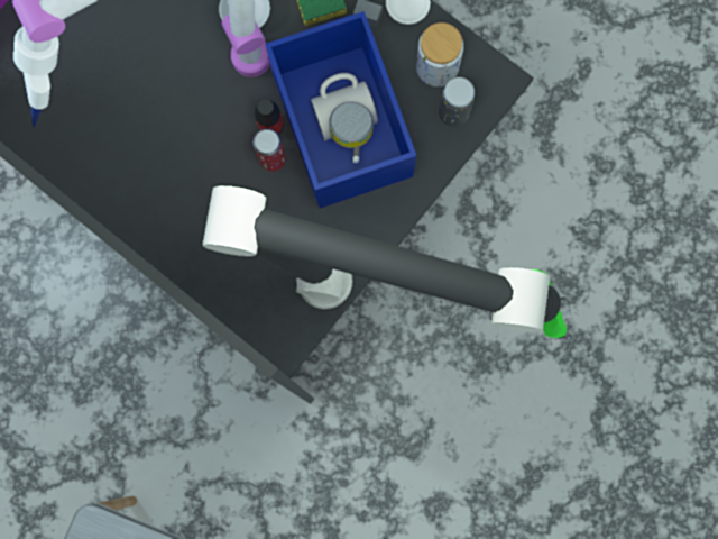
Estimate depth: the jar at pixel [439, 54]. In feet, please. ~7.1 ft.
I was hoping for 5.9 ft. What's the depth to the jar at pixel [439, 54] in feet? ~7.1 ft.
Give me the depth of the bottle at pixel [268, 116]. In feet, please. ~7.1 ft.
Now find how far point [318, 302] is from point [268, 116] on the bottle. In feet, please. ~1.2 ft.
